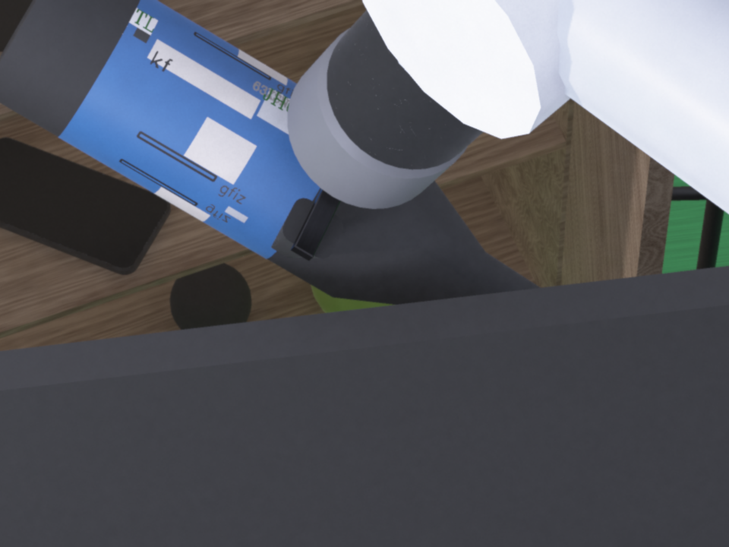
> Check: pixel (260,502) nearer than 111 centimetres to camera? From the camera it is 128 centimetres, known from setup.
no
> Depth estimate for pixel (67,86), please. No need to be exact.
around 120 centimetres
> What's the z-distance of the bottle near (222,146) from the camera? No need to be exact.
around 120 centimetres
